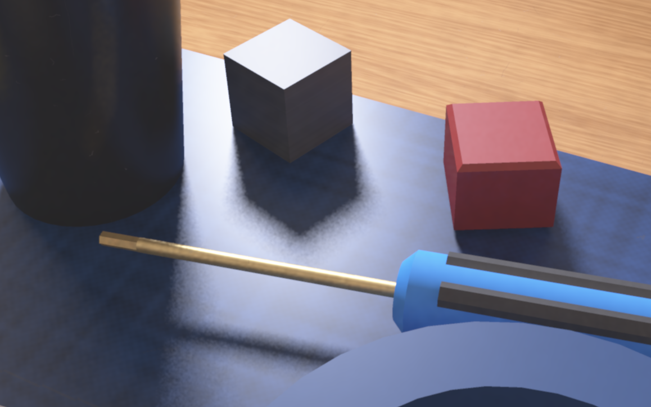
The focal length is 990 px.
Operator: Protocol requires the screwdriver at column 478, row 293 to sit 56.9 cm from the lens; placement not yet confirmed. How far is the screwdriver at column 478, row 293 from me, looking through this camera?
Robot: The distance between the lens and the screwdriver at column 478, row 293 is 21 cm.
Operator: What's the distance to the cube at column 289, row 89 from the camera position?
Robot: The range from the camera to the cube at column 289, row 89 is 26.2 cm.
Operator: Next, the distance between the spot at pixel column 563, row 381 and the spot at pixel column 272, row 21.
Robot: Between the spot at pixel column 563, row 381 and the spot at pixel column 272, row 21, the distance is 141.6 cm.
